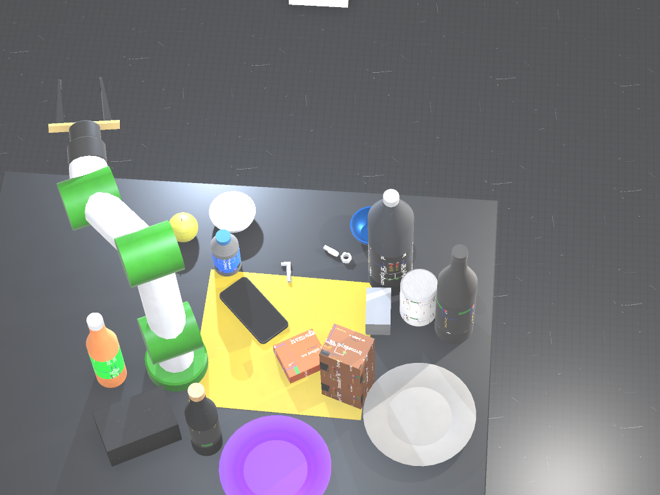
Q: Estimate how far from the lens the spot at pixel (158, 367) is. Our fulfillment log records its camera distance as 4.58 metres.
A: 4.58 metres
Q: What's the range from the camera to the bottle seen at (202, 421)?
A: Approximately 4.33 metres
